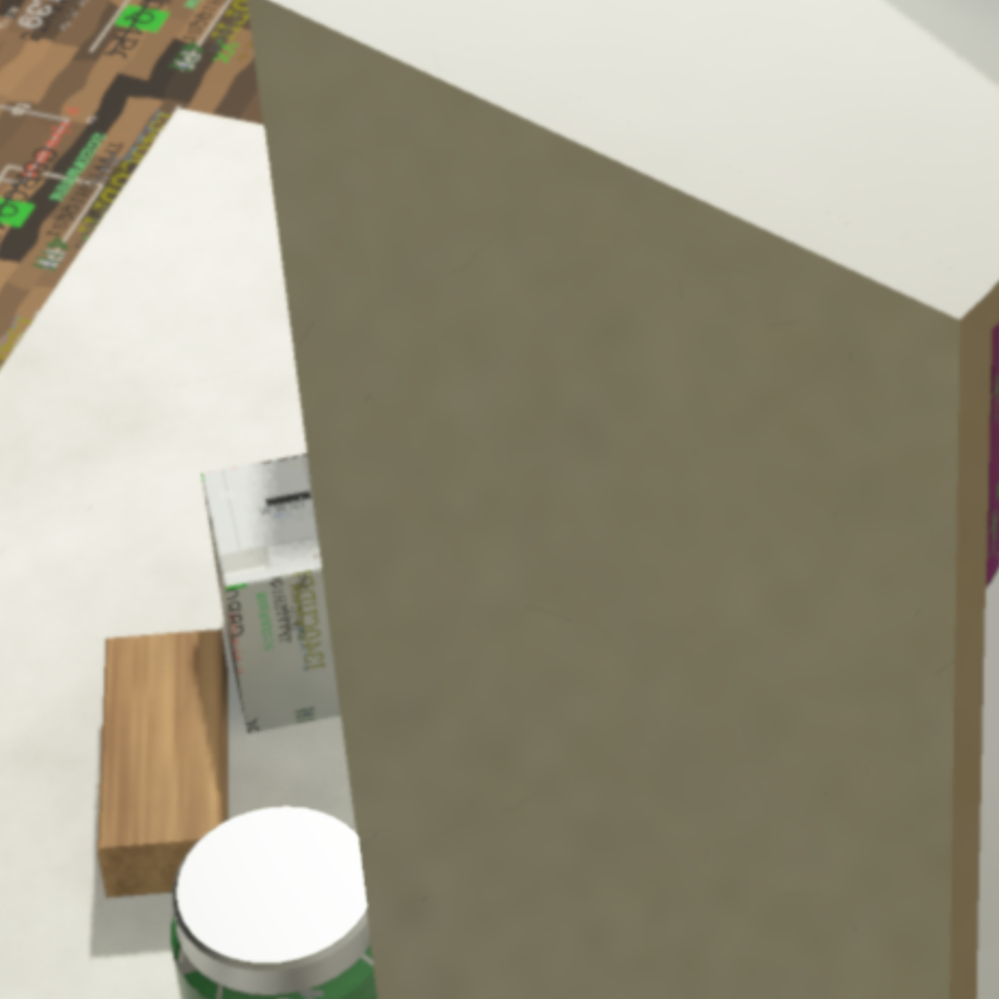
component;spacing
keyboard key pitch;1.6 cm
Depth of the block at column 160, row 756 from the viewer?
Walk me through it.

Physical size ≈ 4.5 cm
Endpoints: (102, 762), (227, 762)
Apparent size = 227 − 102 = 125 px
Focal length ≈ 3950 px
Distance from the camera = focal length × physical size ÷ apparent size = 3950 × 4.5 ÷ 125 = 142.2 cm
